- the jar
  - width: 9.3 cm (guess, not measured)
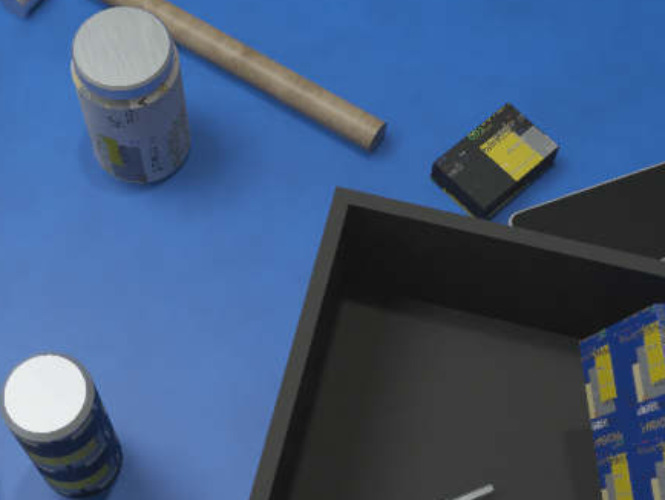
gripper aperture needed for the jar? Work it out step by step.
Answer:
Distance from the camera ≈ 79.4 cm
Edge pixels: (81, 107), (181, 82)
Size in pixels = √((181 − 81)² + (107 − 82)²) = 103 px
Focal length ≈ 1200 px
Actual size = distance from the camera × size in pixels / focal length = 79.4 × 103 / 1200 = 6.8 cm
